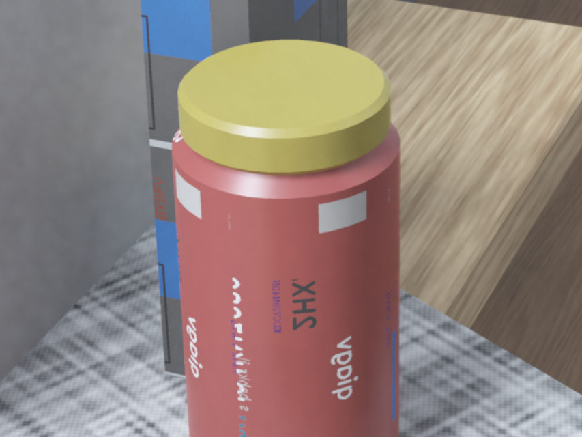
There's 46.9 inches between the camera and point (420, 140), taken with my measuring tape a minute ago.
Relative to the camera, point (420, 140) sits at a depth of 46.9 inches.
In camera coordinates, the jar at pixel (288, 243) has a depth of 31.8 inches.
